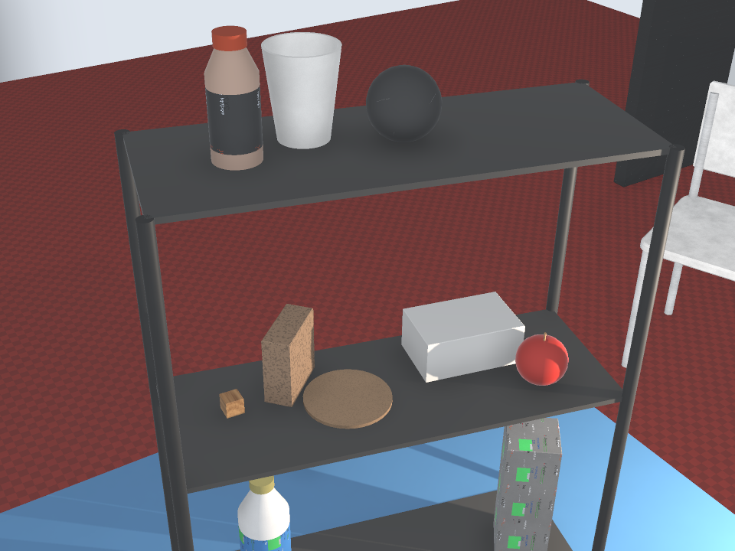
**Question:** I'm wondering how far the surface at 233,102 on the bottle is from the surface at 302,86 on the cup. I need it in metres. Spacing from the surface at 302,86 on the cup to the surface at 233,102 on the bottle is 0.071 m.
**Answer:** 0.071

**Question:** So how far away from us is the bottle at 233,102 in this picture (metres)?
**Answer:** 0.841

